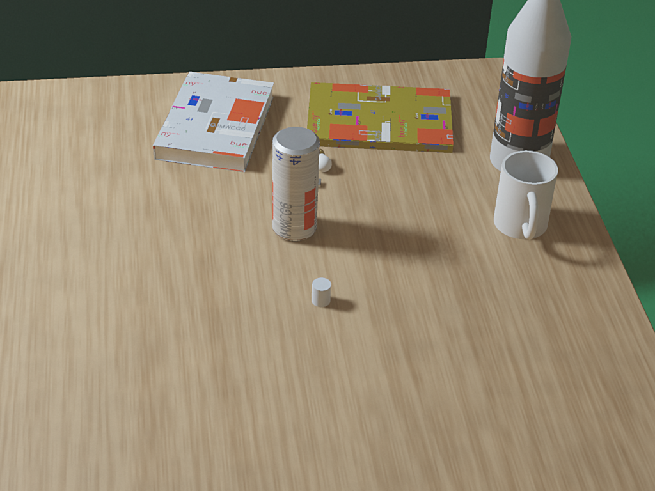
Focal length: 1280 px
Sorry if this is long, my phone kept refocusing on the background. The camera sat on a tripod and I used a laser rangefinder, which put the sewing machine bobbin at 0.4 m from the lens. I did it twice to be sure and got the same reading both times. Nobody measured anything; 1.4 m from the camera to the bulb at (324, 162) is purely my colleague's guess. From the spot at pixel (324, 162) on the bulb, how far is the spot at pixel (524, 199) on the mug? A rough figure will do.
0.3 m
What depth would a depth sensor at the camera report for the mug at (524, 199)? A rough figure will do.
1.5 m
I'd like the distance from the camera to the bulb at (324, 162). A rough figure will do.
1.6 m
